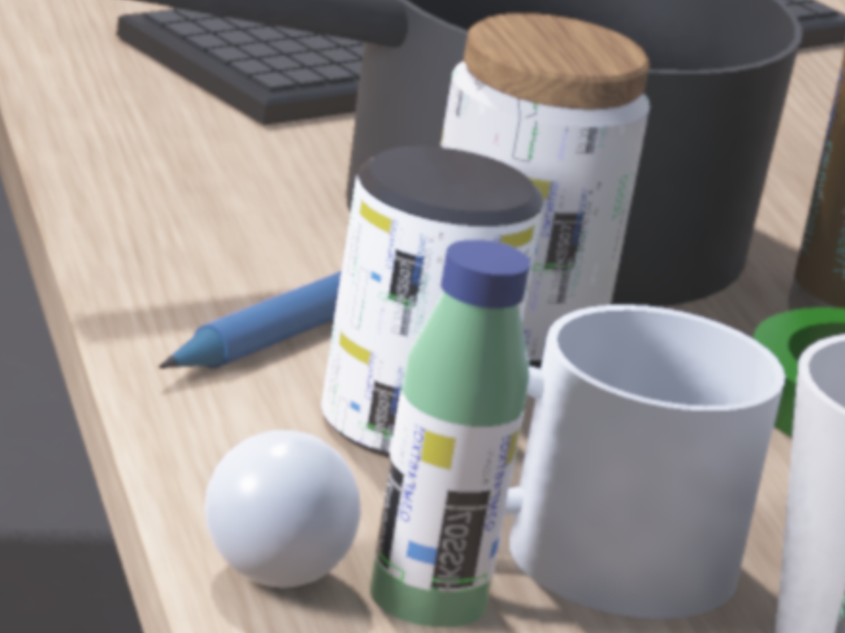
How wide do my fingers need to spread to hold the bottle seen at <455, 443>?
Probably around 1.7 inches.

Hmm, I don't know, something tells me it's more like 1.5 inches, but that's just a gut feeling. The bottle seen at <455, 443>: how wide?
Around 1.7 inches, I'd say.

